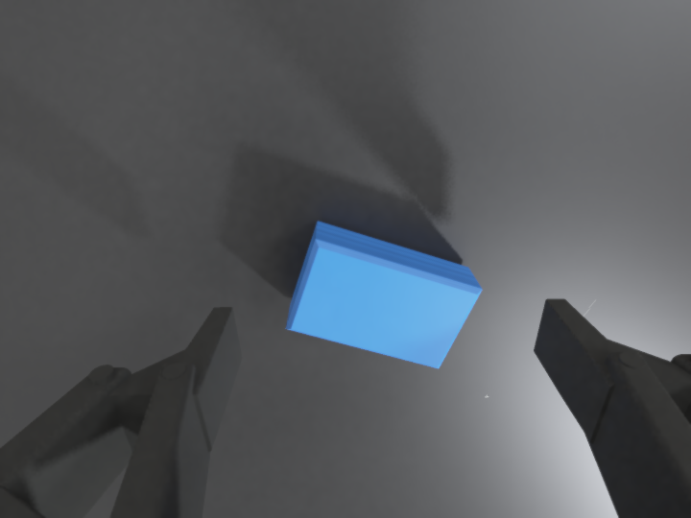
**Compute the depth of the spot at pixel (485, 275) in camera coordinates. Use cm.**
~13.3 cm.

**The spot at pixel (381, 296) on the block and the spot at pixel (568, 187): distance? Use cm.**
~6.3 cm.

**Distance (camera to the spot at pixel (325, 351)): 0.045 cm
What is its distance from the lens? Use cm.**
About 14.5 cm, going by the photo. Is 0.045 cm a typo?

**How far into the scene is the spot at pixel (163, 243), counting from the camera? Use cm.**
~12.6 cm.

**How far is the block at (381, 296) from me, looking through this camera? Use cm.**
~11.7 cm.

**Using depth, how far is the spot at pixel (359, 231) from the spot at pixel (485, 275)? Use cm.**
~4.3 cm.

